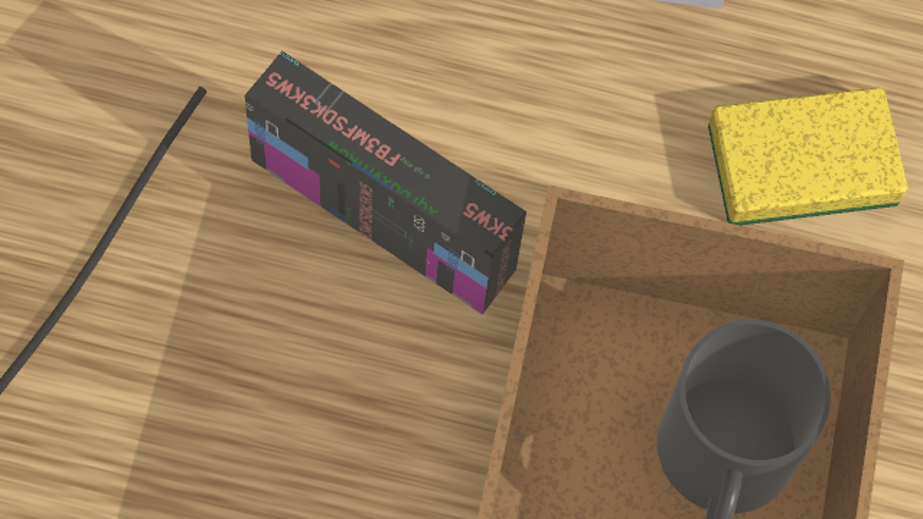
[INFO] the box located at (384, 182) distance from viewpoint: 125 cm
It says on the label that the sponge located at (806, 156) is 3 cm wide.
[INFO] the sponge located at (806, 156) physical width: 3 cm
